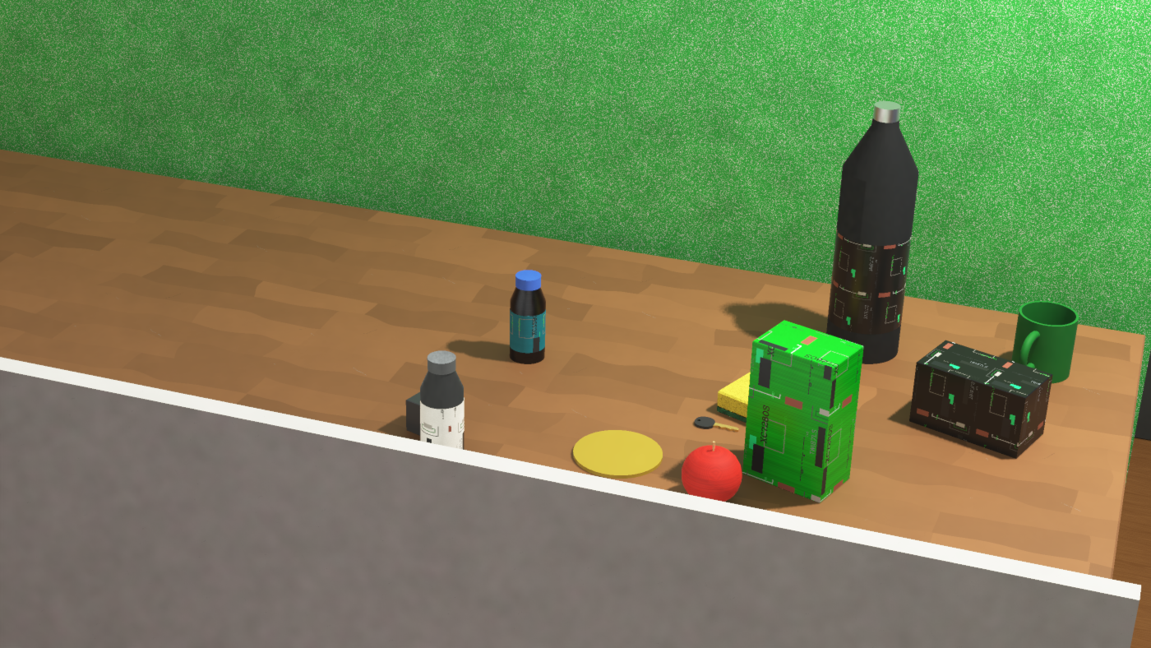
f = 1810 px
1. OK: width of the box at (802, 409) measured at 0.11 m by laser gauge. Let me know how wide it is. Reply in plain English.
Measured across, the box at (802, 409) comes to 0.11 m.
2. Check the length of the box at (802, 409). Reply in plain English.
Along its longest axis, the box at (802, 409) measures 0.17 m.
